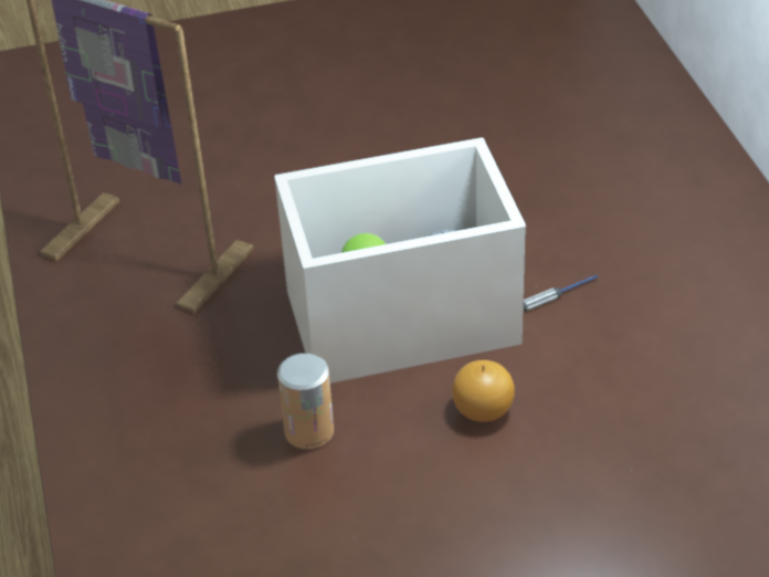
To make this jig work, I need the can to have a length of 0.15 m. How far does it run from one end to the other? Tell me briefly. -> Roughly 0.13 m at its longest.
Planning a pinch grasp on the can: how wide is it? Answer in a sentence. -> I'd say 0.06 m.
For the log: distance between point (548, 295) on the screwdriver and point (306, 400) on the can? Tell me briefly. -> 0.44 m
